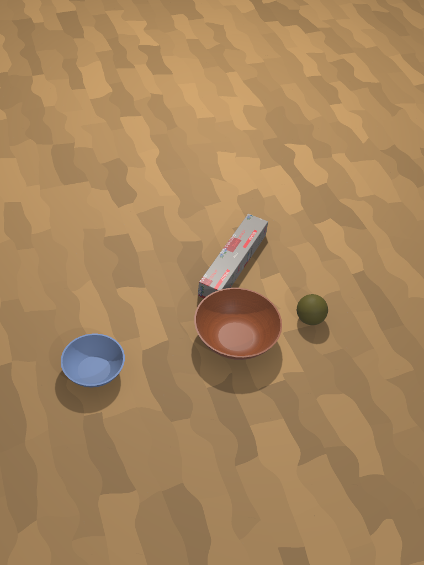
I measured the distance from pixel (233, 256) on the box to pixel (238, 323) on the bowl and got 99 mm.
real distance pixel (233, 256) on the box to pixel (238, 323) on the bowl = 99 mm.
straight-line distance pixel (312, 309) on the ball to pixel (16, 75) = 728 mm.
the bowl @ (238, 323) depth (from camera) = 880 mm.
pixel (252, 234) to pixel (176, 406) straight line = 283 mm.
